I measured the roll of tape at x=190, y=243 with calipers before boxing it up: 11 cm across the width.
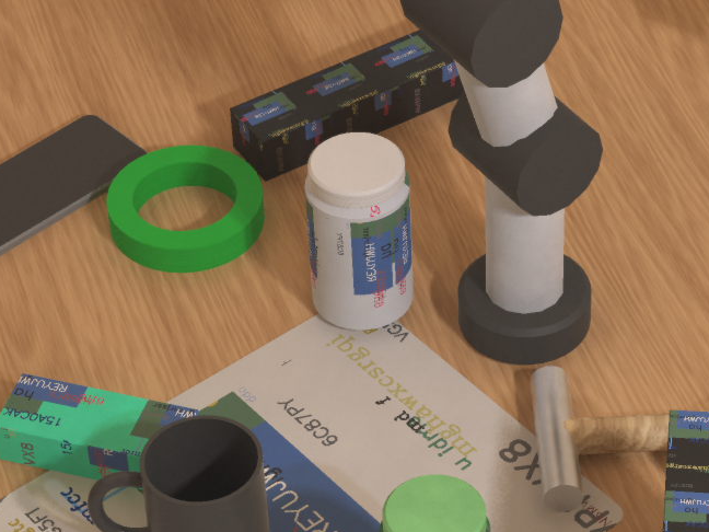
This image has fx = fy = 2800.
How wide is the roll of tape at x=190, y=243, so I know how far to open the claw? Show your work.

Real span = 11.0 cm, as given
No estimate is needed, so the answer is 11.0 cm.
